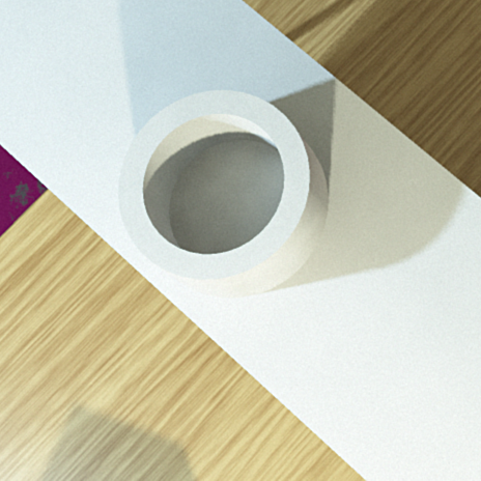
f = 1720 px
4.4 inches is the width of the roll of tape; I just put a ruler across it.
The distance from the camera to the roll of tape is 36.8 inches.
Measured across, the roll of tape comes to 4.4 inches.
